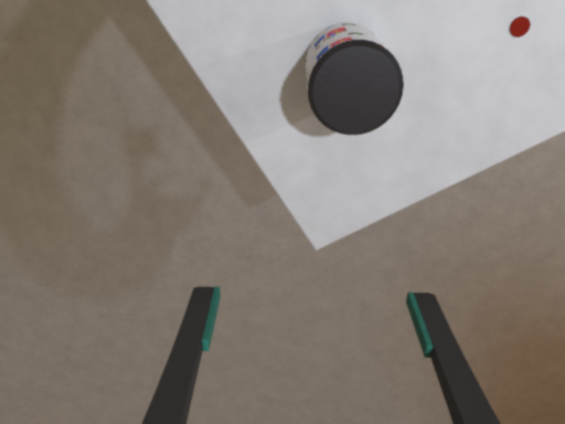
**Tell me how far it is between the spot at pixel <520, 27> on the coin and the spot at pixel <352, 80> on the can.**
19.8 centimeters

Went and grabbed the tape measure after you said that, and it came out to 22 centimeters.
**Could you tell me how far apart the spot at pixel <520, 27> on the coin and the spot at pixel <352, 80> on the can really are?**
22 centimeters

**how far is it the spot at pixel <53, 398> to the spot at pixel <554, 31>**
248.7 centimeters

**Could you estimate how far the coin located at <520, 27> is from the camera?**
47.5 centimeters

